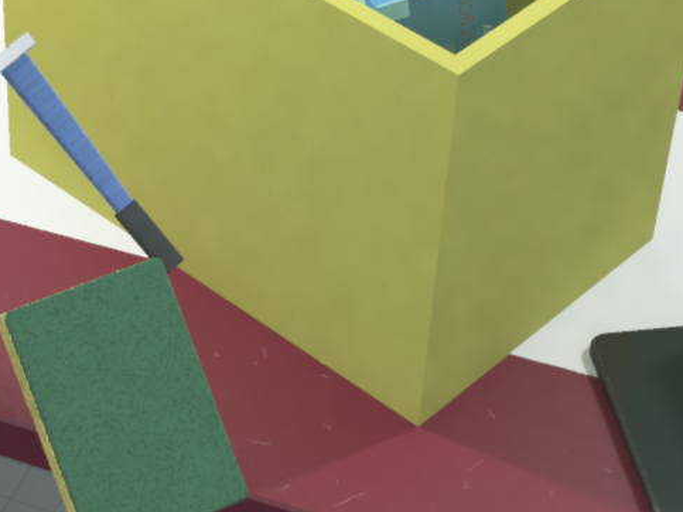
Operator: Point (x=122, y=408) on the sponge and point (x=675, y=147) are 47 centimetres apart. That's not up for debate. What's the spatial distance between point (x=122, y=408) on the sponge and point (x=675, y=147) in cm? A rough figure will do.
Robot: 47
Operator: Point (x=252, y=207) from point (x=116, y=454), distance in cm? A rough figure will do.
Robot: 25
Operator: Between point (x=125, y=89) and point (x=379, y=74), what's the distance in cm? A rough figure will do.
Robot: 17
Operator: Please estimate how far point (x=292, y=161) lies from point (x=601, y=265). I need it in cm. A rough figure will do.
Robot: 19
